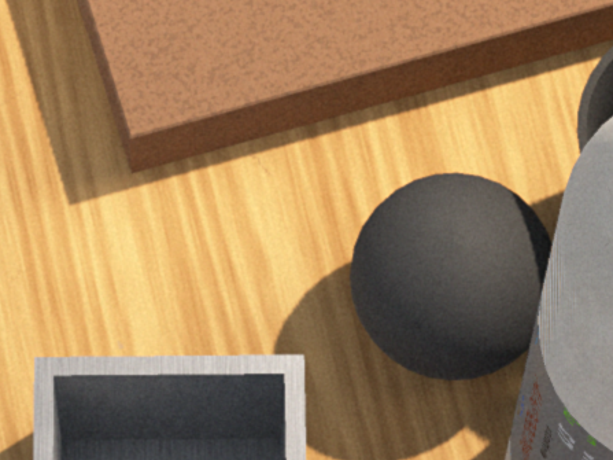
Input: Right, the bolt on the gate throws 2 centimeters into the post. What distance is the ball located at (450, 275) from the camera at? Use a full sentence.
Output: The scene depth at the ball located at (450, 275) is 122 centimeters.
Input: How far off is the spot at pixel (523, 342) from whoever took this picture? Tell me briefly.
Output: The depth of the spot at pixel (523, 342) is 124 centimeters.
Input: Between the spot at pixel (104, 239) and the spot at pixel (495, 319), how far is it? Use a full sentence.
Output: Going straight from the spot at pixel (495, 319) to the spot at pixel (104, 239) covers 14 centimeters.
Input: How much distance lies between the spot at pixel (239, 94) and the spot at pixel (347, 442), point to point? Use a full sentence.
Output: The direct distance between the spot at pixel (239, 94) and the spot at pixel (347, 442) works out to 12 centimeters.
